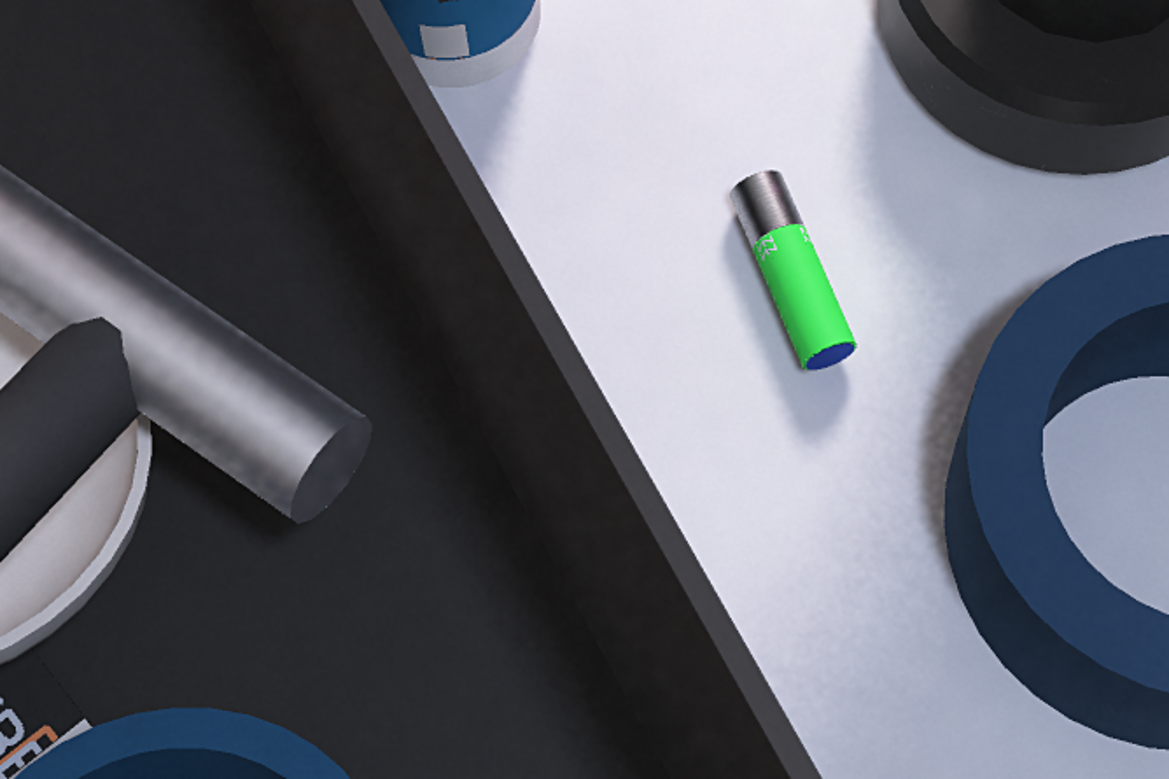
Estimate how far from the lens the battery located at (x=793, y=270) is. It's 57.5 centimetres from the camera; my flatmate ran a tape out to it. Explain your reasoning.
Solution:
Distance = 57.5 cm (as stated)
No estimate is needed, so the answer is 57.5 cm.
